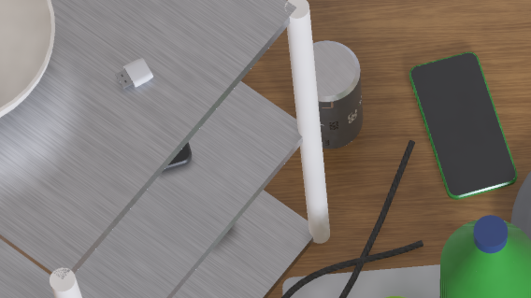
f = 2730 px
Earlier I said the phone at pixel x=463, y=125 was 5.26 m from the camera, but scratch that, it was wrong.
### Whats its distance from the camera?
2.76 m

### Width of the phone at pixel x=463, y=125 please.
0.07 m

